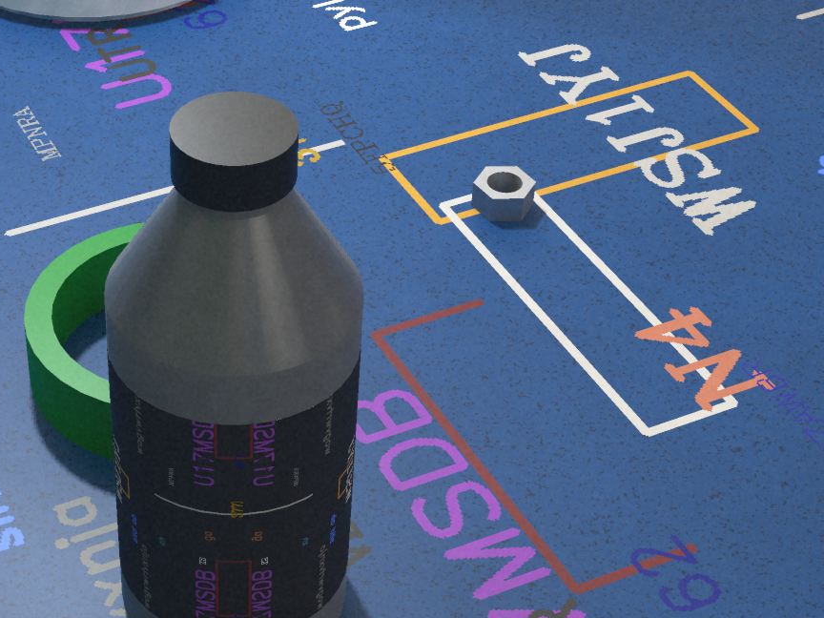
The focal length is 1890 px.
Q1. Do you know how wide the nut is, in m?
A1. approx. 0.022 m

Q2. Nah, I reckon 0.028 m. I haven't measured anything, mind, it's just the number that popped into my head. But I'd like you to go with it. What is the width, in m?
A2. approx. 0.022 m

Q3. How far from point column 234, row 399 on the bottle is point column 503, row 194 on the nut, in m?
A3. approx. 0.246 m

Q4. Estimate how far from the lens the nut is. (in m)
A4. approx. 0.667 m

